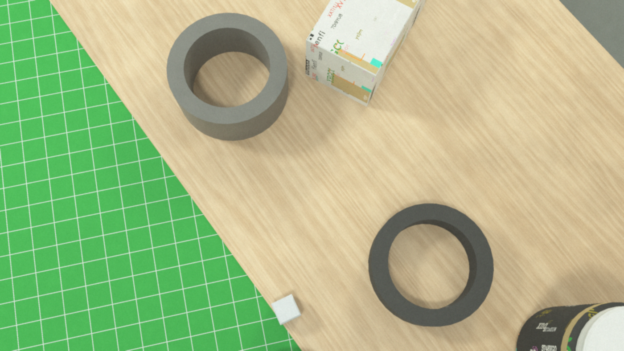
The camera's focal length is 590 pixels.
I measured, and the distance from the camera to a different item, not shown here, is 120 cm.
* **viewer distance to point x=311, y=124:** 55.8 cm
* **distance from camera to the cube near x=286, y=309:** 49.7 cm
